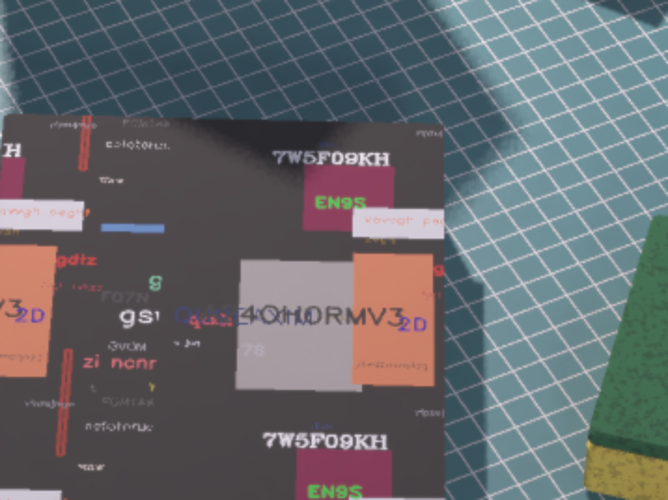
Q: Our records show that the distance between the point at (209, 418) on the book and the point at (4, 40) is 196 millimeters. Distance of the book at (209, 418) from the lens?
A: About 1096 millimeters.
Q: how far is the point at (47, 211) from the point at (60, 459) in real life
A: About 92 millimeters.
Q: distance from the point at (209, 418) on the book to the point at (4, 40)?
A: 196 millimeters.
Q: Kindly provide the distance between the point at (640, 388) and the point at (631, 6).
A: About 184 millimeters.
